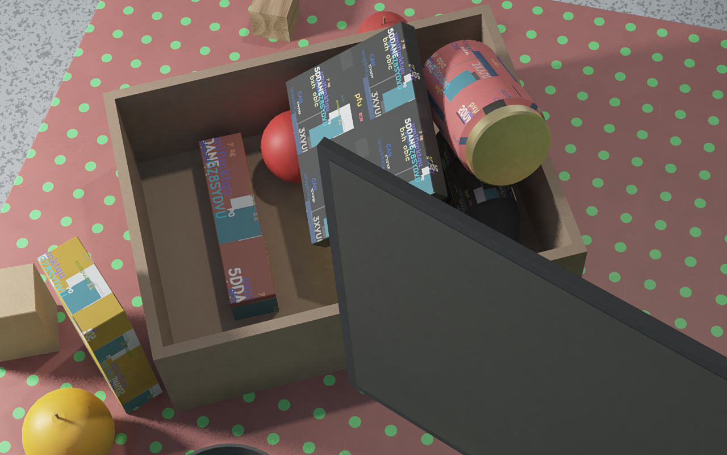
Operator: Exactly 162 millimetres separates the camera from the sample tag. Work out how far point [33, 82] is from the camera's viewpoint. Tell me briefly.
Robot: The camera is separated from point [33, 82] by 2410 millimetres.
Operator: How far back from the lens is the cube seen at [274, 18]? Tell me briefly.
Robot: Seen from the camera, the cube seen at [274, 18] lies at a depth of 1413 millimetres.
